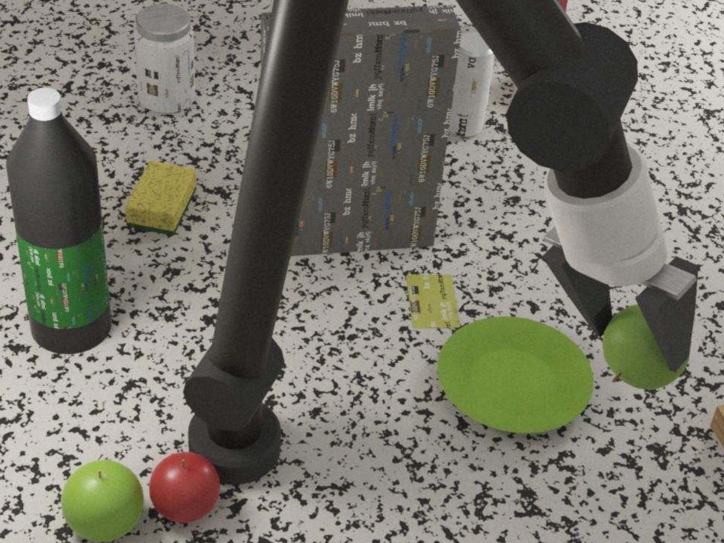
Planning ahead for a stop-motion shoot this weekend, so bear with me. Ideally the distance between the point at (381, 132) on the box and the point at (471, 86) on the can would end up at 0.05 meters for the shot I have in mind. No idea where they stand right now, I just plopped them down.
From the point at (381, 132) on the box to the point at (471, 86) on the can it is 0.27 meters.
